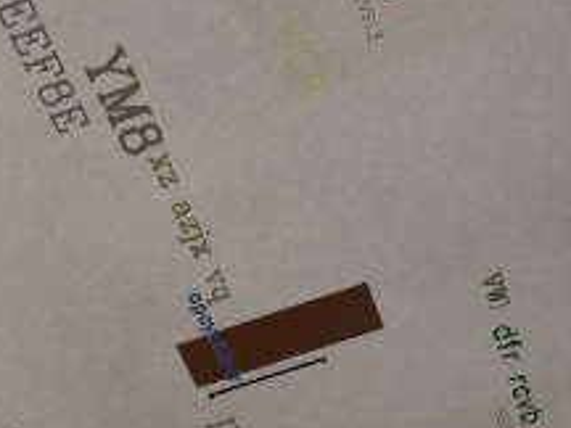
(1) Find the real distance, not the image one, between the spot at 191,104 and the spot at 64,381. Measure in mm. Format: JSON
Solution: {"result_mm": 33}
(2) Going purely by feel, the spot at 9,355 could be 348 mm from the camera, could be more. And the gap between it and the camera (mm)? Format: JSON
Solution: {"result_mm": 111}
